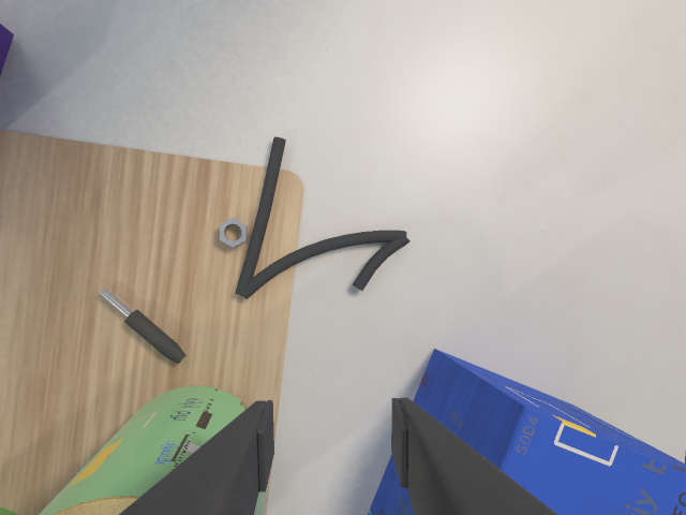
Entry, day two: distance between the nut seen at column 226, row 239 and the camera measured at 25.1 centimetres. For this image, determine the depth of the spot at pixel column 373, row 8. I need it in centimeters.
27
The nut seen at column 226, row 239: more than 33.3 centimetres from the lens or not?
No.
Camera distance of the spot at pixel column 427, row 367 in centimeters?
27.4
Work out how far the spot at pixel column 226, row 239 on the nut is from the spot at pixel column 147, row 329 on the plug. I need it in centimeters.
6.6
